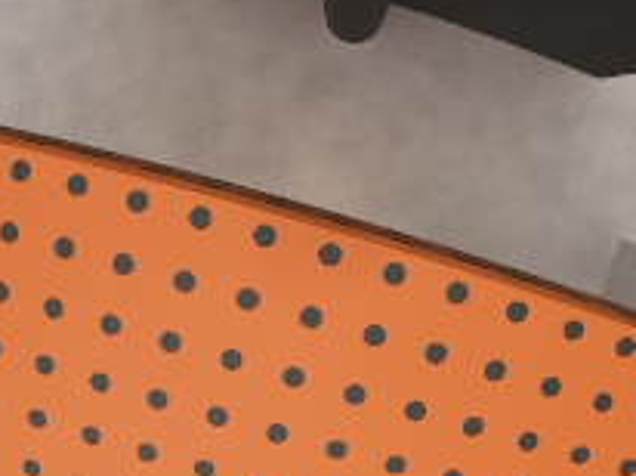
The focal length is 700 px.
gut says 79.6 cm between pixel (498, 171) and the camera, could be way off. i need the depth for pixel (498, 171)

110.2 cm

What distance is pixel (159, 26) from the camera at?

108 cm

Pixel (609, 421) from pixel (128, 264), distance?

14.7 cm

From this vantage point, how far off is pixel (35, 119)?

110.7 cm

